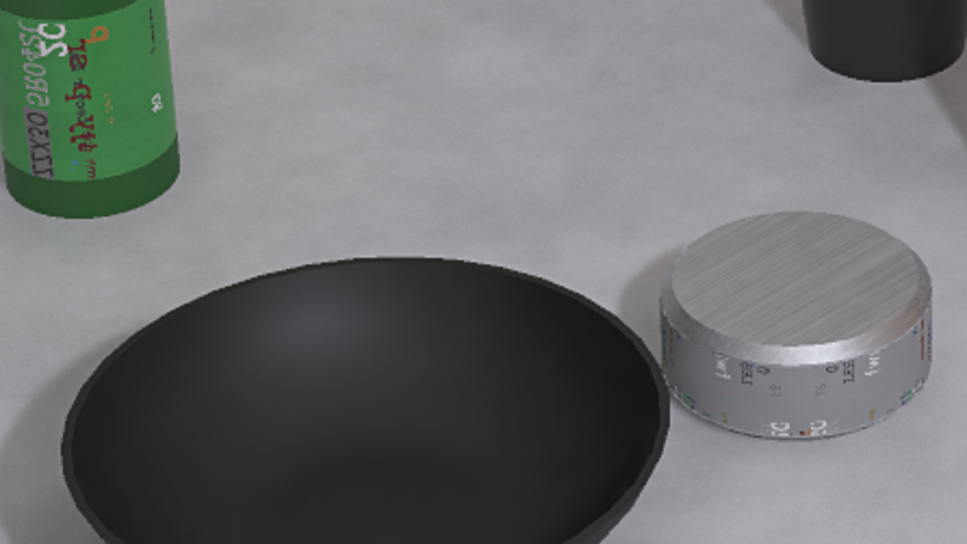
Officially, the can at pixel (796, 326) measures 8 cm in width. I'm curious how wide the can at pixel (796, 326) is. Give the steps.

Actual size ≈ 8.0 cm, as given
So the width is 8.0 cm.
